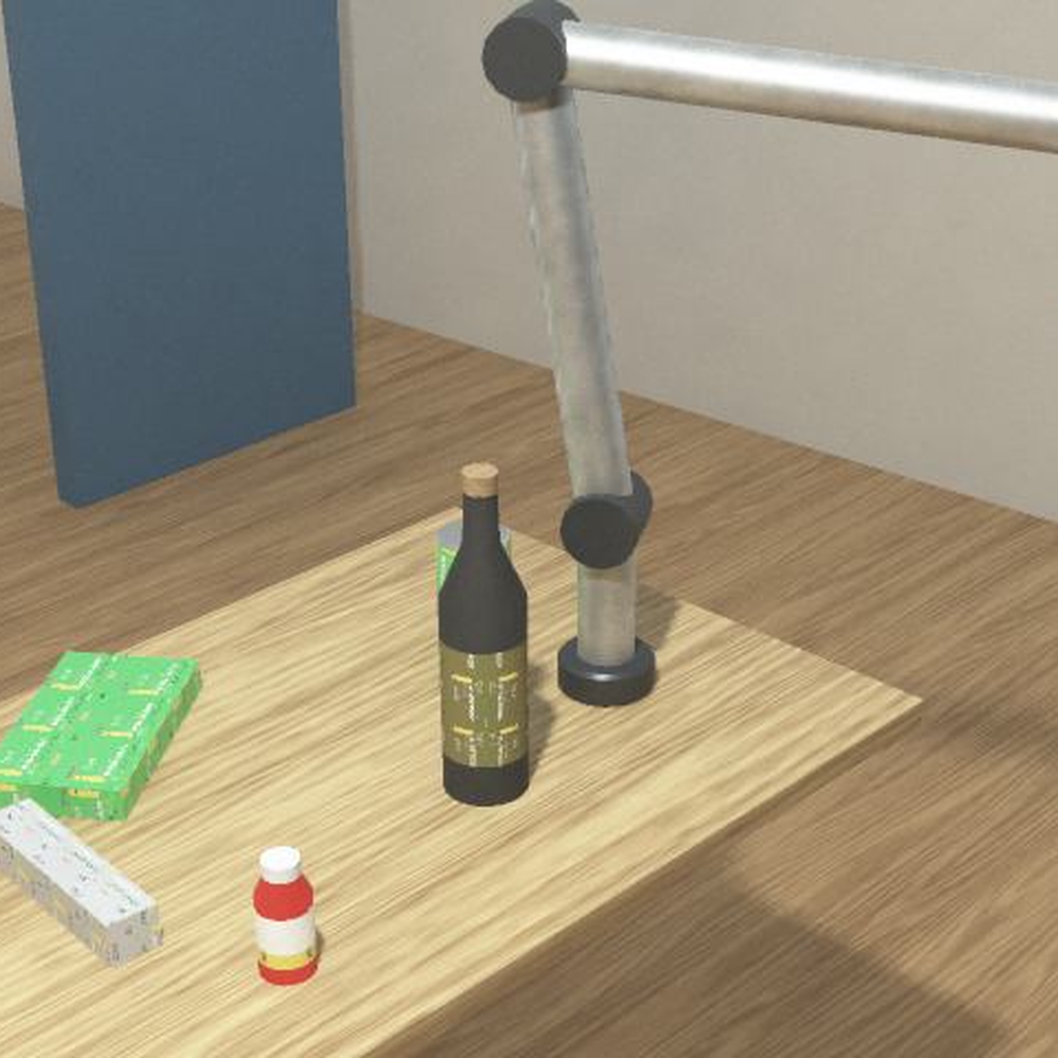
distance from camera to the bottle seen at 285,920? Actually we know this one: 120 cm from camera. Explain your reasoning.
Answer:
Depth = 120.0 cm (as stated)
Answer: 120.0 cm
